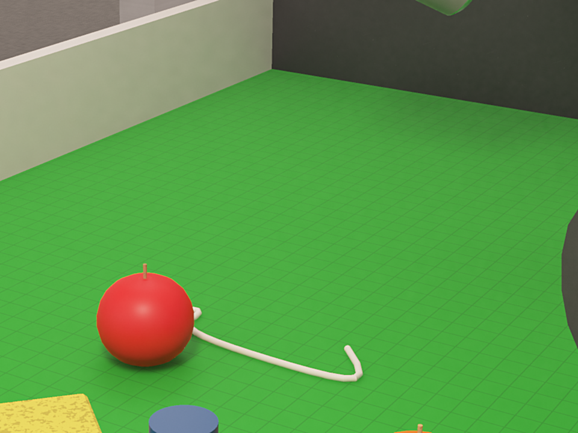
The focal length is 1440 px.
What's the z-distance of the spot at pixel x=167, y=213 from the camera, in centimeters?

Around 127.9 cm

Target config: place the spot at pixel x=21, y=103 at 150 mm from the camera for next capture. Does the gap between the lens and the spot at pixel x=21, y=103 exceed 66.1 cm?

Yes

